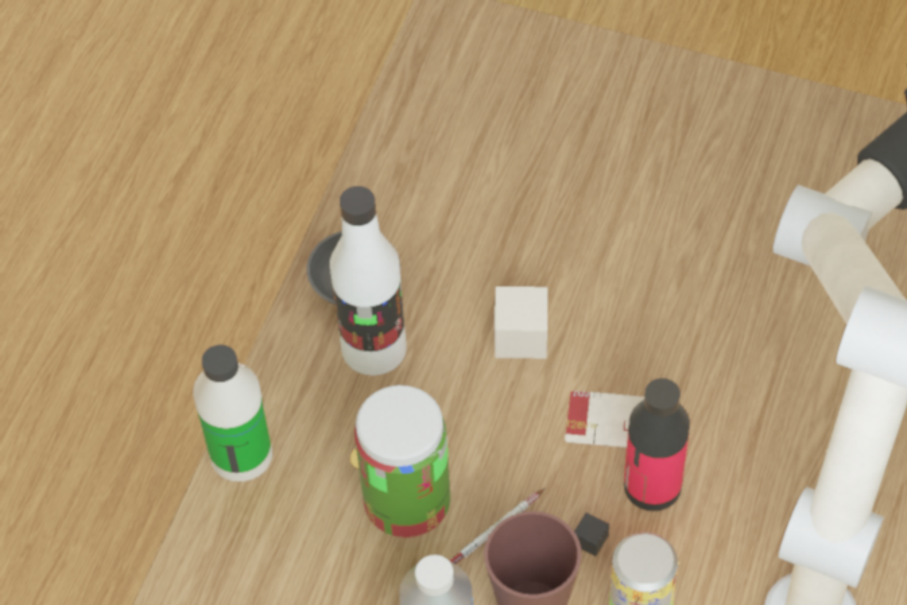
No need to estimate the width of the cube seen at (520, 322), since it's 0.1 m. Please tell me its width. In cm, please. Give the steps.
Physical size = 10.0 cm (as stated)
So the width is 10.0 cm.
